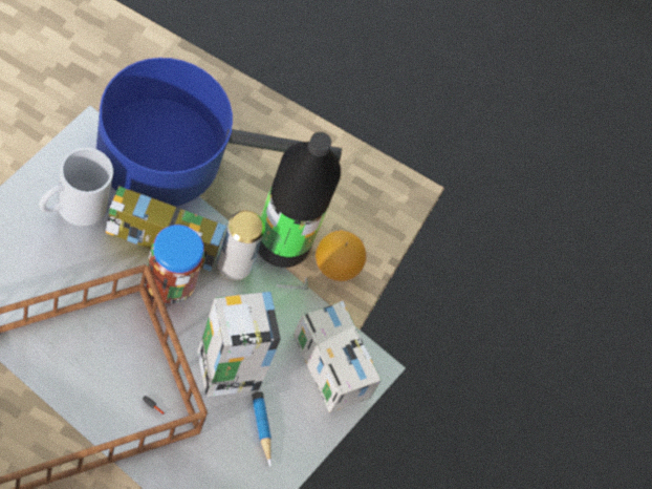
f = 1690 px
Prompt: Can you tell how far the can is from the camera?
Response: 2.42 m

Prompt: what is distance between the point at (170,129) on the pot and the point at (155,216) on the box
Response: 0.21 m

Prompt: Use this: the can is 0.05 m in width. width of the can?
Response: 0.05 m

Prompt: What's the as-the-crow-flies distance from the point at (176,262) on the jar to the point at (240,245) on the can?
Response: 0.1 m

